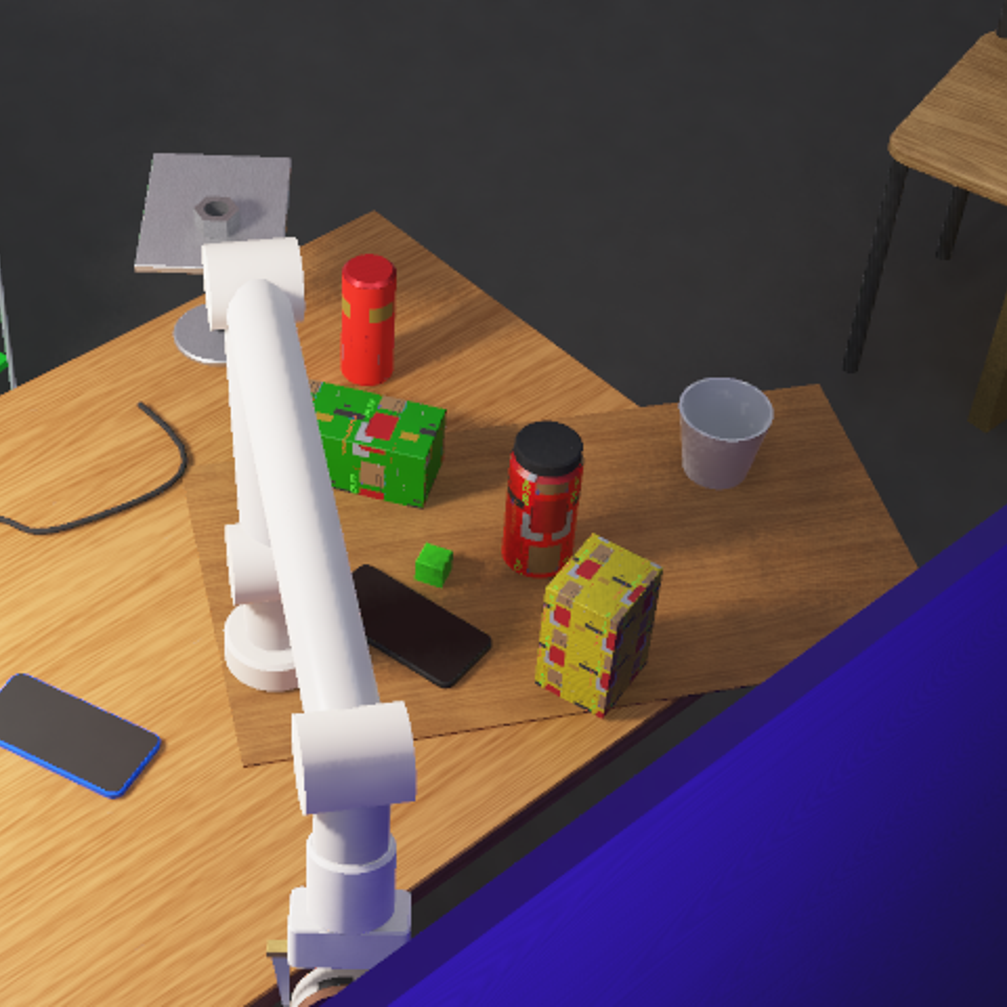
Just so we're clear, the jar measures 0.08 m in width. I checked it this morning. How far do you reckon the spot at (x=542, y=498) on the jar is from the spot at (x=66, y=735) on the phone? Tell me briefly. Straight line: 0.58 m.
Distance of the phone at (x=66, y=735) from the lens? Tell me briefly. 2.2 m from the camera.
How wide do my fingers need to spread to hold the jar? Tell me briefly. 0.08 m
